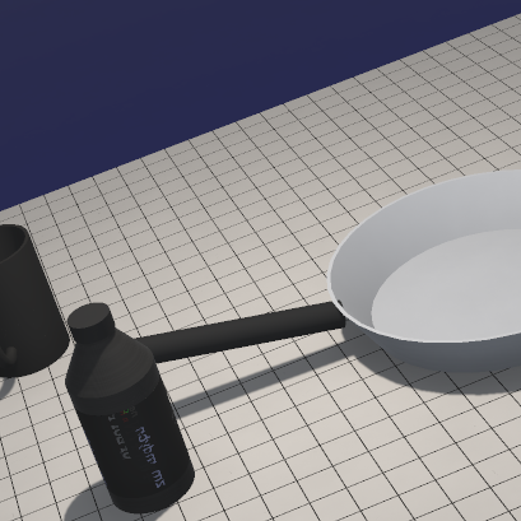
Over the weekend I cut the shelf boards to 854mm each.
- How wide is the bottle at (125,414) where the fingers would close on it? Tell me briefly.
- Just about 62mm.
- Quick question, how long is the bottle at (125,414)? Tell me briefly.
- around 157mm
